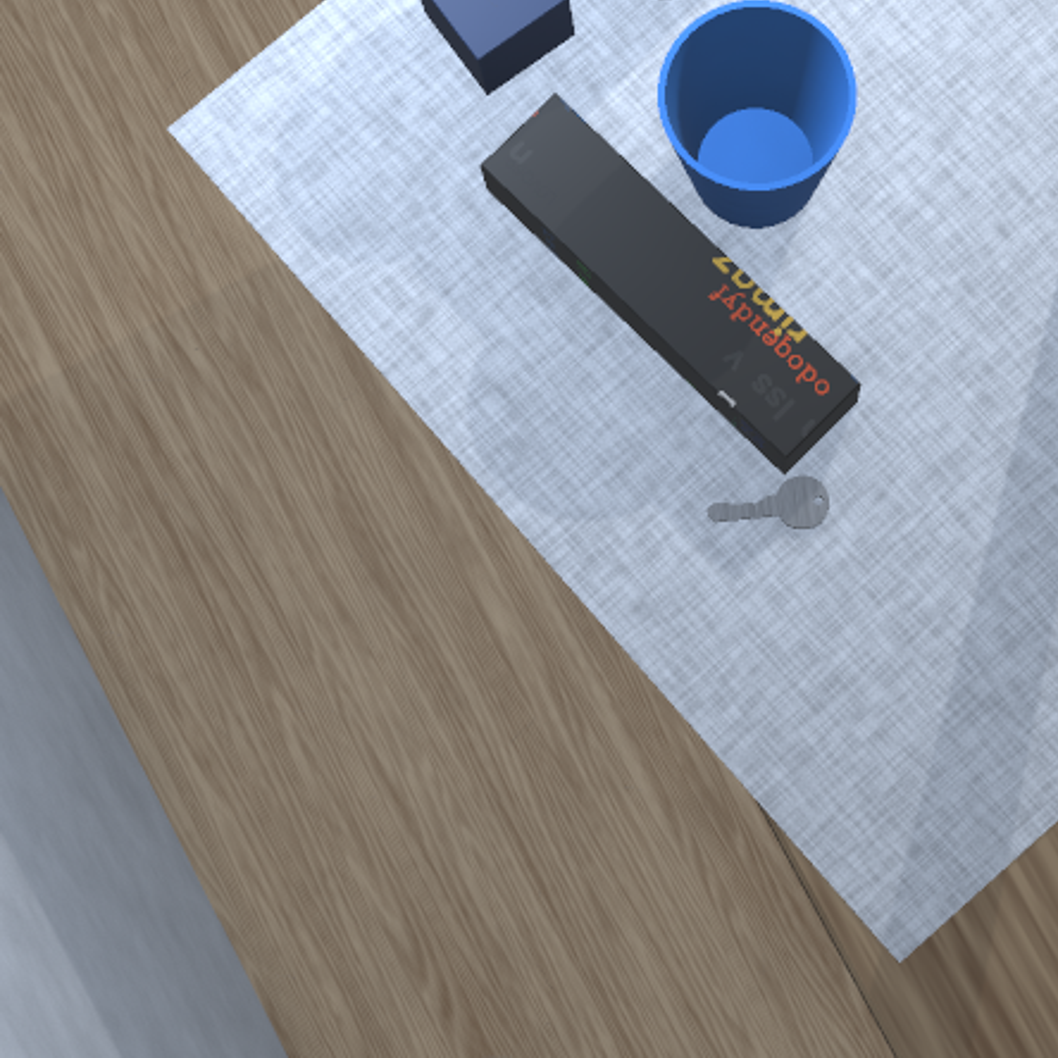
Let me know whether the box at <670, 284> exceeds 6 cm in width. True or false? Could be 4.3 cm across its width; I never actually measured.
false
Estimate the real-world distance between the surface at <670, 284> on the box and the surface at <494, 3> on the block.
That's roughly 14.2 cm.
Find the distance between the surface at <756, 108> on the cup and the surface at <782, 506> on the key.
About 17.8 cm, straight-line.
